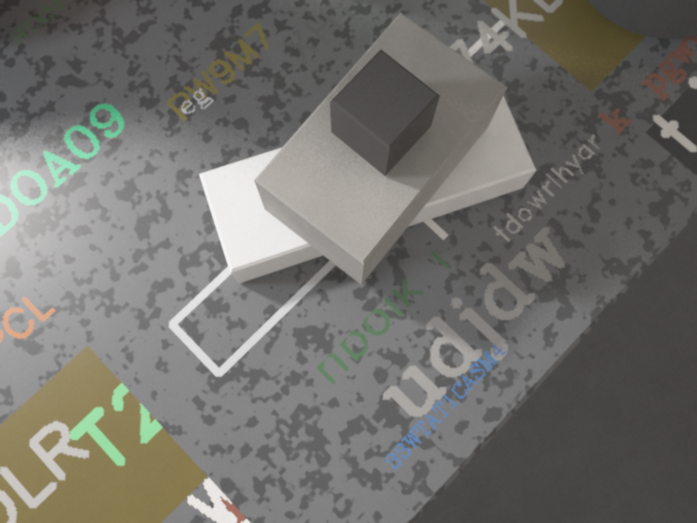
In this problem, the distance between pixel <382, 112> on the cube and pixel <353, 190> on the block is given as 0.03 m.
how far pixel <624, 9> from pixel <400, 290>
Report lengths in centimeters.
15.1 centimetres
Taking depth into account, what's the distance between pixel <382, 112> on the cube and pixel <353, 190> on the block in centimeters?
3 centimetres
